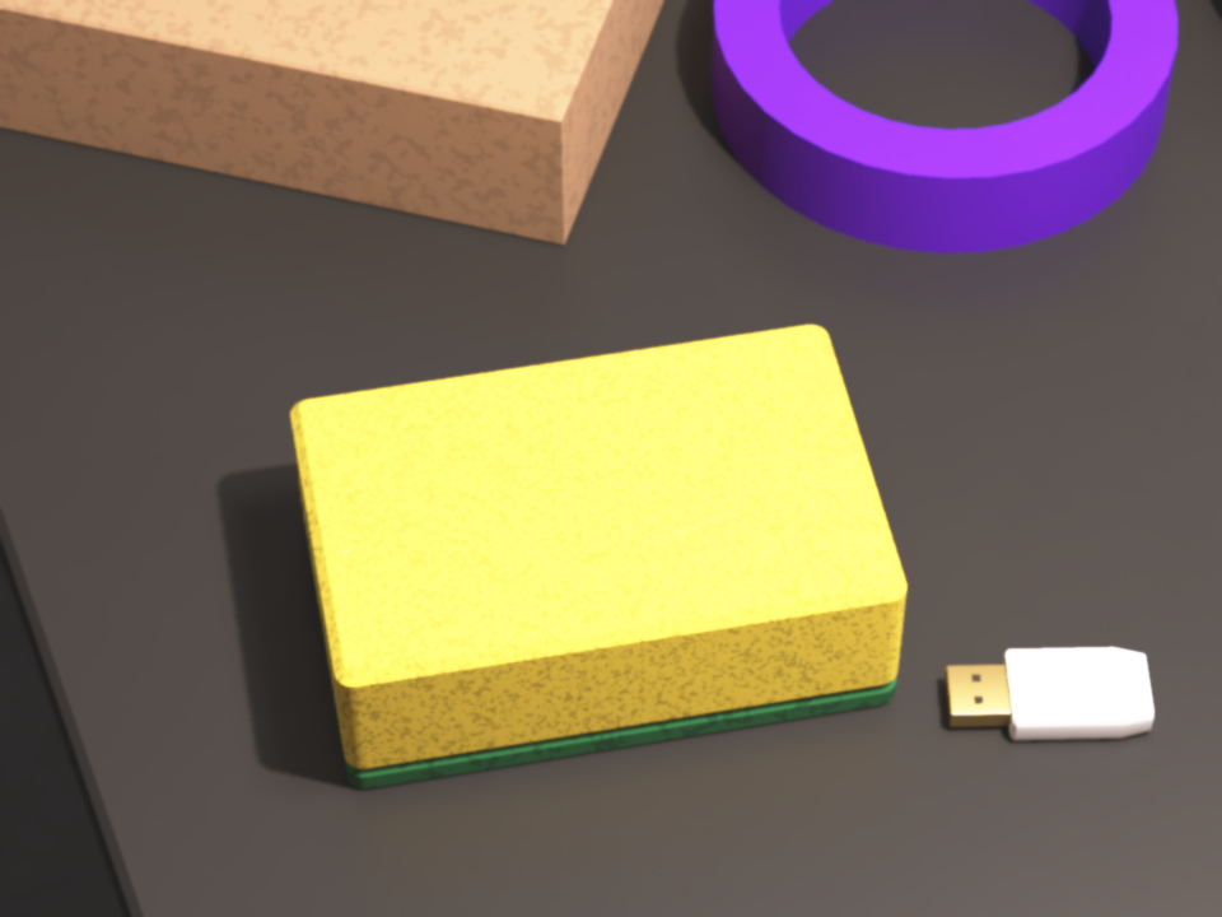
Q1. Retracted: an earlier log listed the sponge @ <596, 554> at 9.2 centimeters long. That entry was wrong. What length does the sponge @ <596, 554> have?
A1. Roughly 11.1 centimeters.

